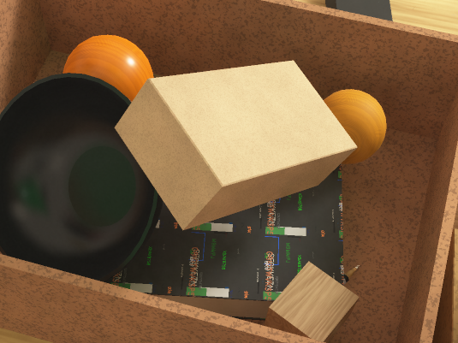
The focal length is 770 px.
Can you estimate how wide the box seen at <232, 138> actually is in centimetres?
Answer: approx. 9.6 centimeters
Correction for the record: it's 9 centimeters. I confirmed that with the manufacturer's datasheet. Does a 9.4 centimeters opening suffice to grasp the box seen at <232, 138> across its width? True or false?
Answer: true
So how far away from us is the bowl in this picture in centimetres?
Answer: approx. 58.6 centimeters
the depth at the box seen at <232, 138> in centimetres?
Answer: approx. 46.5 centimeters
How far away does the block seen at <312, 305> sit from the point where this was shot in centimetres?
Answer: approx. 52.5 centimeters
